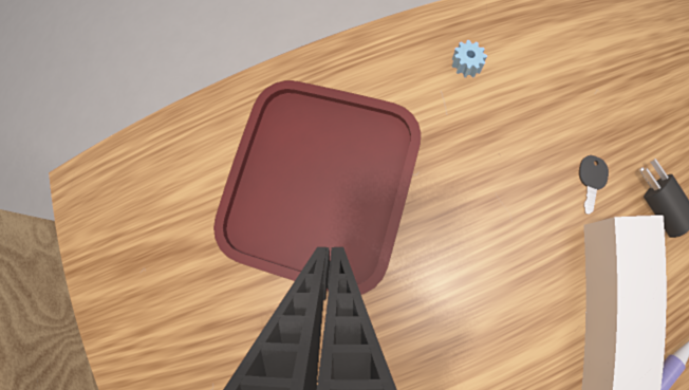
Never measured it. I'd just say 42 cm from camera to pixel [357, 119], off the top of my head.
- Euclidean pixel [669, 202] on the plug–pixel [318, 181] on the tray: 25.6 cm
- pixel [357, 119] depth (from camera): 27.1 cm
